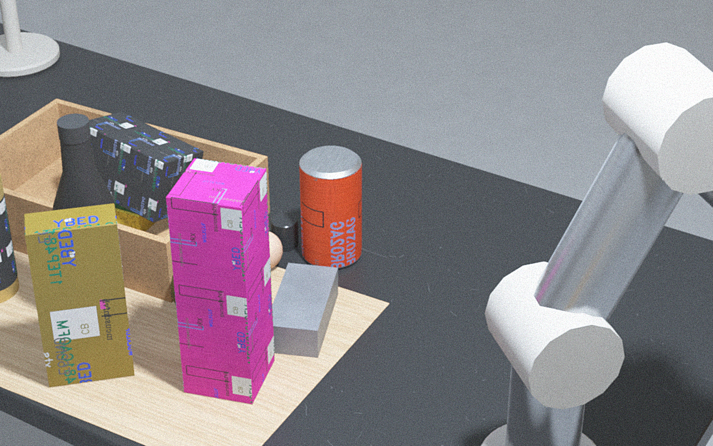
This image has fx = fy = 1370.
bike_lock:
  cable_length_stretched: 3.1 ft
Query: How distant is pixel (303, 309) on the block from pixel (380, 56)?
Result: approx 6.6 ft
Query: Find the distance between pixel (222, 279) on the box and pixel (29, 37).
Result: My estimate is 2.8 ft.
